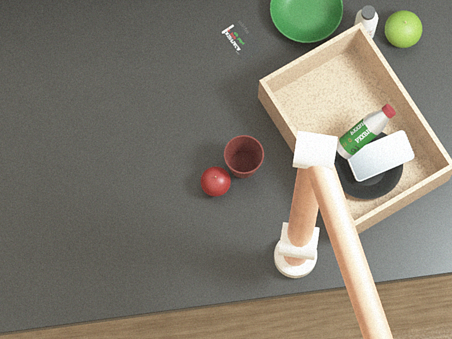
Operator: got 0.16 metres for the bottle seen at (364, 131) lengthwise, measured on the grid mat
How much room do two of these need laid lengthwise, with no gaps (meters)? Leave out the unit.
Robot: 0.32
